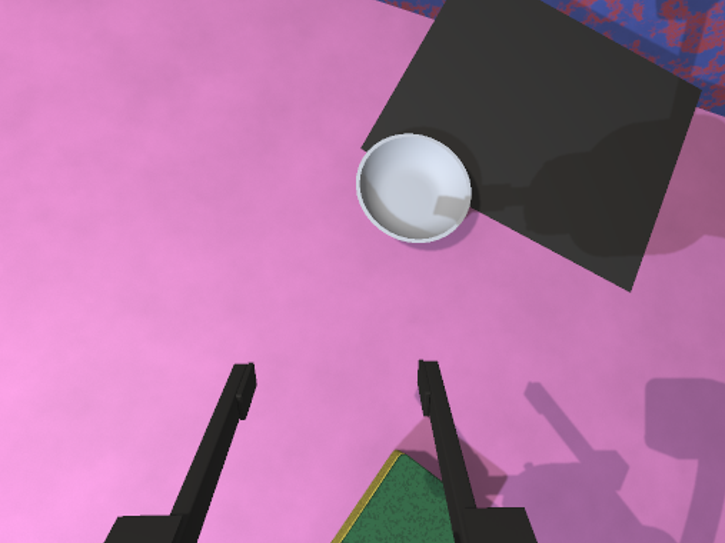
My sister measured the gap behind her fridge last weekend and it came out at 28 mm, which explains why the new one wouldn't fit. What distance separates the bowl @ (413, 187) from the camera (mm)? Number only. 372
